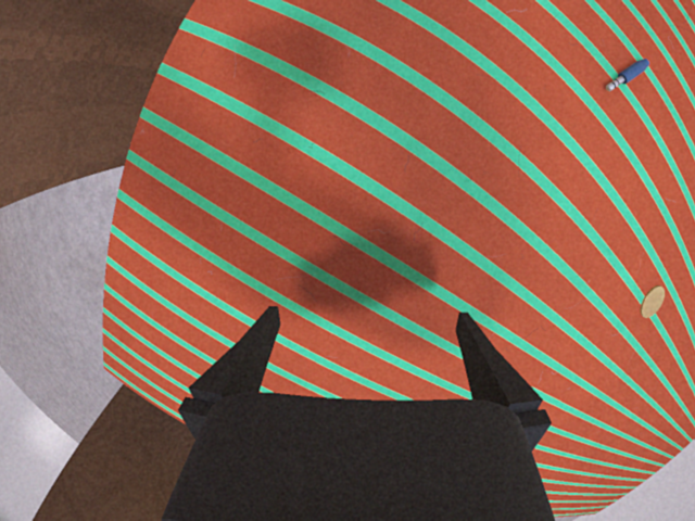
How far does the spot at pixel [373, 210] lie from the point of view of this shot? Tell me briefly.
The spot at pixel [373, 210] has a depth from the camera of 0.137 metres.

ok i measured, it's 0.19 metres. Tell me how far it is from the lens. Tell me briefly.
The camera sees the spot at pixel [373, 210] at a depth of 0.19 metres.

